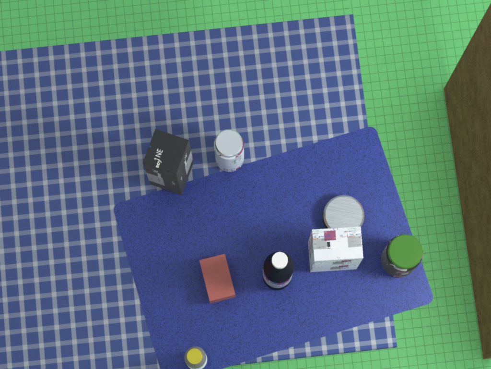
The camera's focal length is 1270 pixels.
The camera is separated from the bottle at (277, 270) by 2.4 m.
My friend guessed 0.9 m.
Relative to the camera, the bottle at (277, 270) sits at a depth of 2.4 m.
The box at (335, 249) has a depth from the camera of 2.5 m.
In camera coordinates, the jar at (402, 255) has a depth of 2.5 m.
